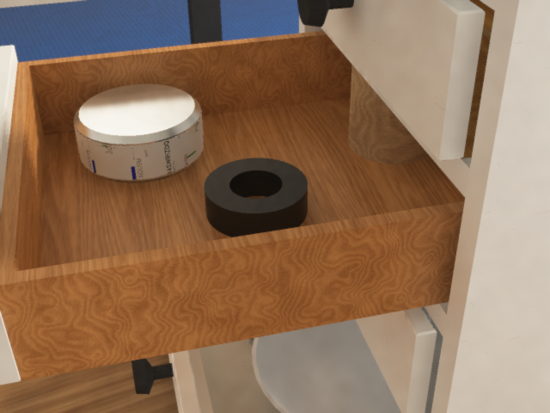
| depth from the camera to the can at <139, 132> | 0.46 meters |
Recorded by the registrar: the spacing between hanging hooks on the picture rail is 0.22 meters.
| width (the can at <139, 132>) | 0.08 meters |
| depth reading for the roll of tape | 0.46 meters |
